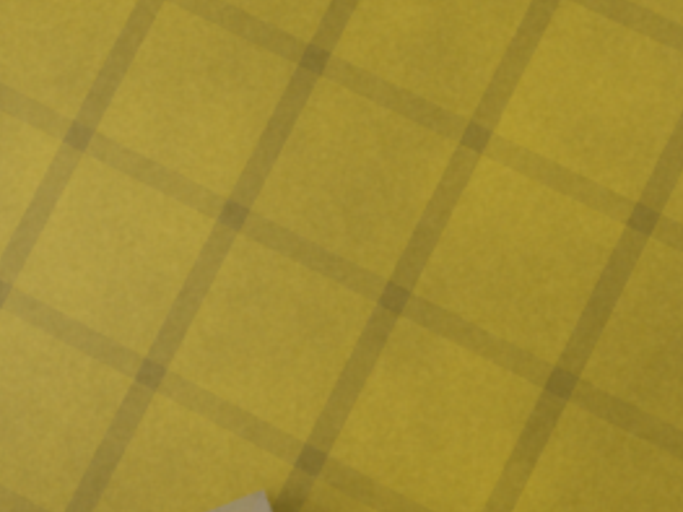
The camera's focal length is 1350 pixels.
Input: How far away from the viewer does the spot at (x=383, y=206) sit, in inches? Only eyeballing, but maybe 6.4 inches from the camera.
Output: roughly 9.8 inches
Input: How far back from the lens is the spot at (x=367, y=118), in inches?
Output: roughly 9.9 inches
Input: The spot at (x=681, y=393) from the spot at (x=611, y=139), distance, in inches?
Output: roughly 1.8 inches
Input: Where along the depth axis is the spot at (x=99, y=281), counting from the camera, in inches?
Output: roughly 9.7 inches
